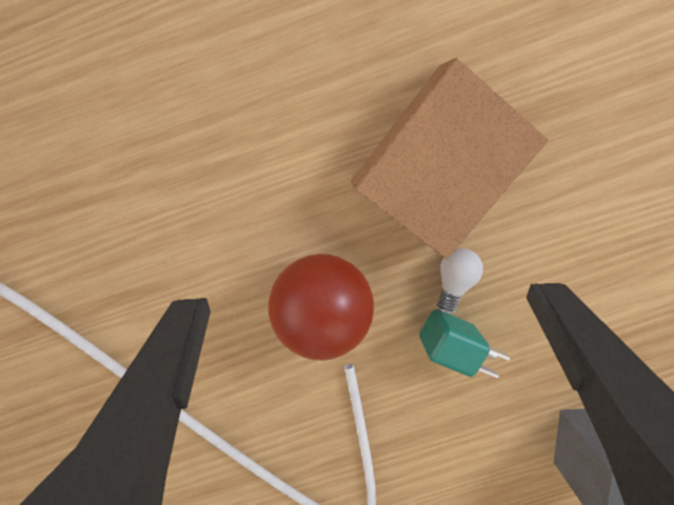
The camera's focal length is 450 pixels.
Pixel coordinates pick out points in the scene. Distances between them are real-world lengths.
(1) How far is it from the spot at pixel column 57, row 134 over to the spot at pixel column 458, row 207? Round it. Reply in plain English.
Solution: 21 cm or so.
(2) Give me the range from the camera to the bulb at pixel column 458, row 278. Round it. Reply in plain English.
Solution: Maybe 25 cm.
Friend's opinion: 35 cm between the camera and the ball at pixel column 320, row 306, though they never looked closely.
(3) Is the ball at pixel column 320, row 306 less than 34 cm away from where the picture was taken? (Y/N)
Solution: Y
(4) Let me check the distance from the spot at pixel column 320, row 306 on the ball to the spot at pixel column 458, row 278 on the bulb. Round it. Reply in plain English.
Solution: The distance is about 8 cm.
